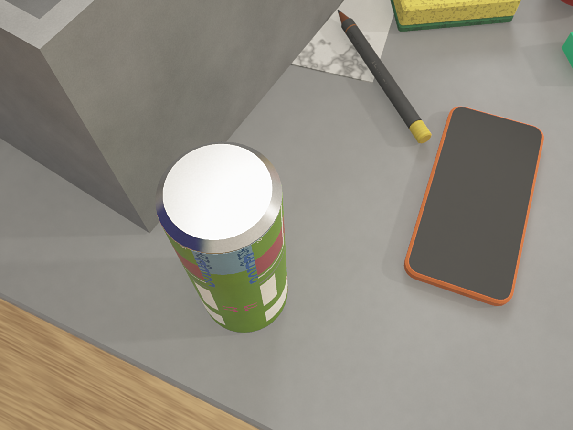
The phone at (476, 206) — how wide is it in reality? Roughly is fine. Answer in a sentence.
The true width of the phone at (476, 206) is 7 cm.

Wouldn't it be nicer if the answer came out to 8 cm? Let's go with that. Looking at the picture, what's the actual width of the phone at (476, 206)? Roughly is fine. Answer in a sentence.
The width across the phone at (476, 206) works out to 7 cm.

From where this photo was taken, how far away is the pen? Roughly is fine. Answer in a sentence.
The distance between the lens and the pen is 40 cm.

